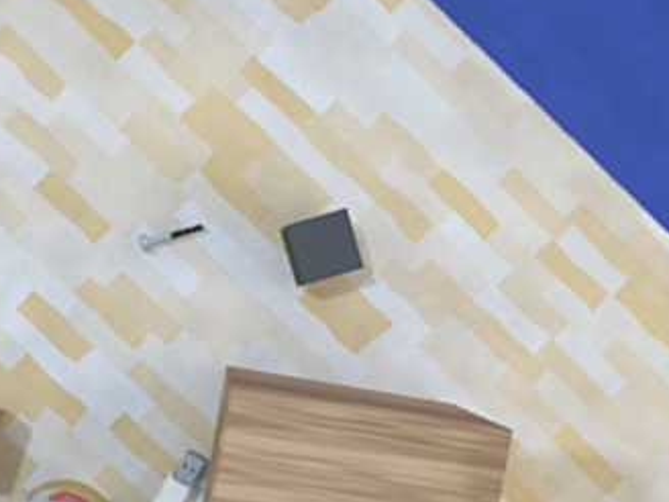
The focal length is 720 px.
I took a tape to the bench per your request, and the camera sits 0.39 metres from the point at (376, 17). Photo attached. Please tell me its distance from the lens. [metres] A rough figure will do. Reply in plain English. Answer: It's 0.39 metres away.
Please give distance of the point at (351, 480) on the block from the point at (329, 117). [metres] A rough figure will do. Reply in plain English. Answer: It comes to 0.19 metres.
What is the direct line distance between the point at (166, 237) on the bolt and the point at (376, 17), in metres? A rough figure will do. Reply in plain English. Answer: Straight line: 0.16 metres.
